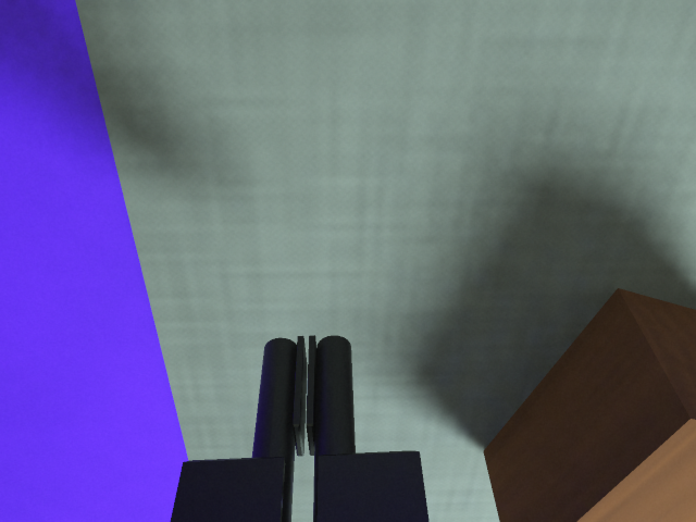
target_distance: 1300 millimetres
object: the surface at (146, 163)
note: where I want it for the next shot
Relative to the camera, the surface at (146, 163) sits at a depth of 136 millimetres.
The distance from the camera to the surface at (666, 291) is 165 millimetres.
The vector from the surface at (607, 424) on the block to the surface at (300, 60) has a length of 112 millimetres.
